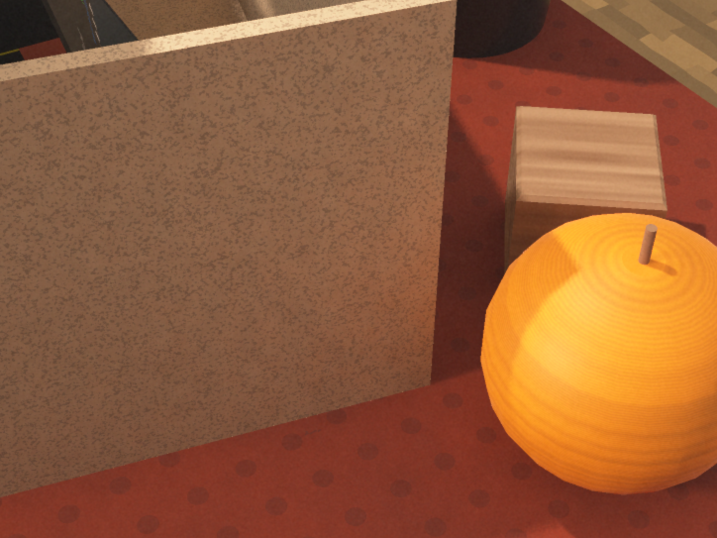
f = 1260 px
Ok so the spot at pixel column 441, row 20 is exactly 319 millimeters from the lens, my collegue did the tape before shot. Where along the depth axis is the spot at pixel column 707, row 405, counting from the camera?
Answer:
That's 346 millimeters.
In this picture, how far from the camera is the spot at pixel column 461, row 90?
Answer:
539 millimeters from the camera.
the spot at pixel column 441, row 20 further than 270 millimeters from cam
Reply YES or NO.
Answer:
YES
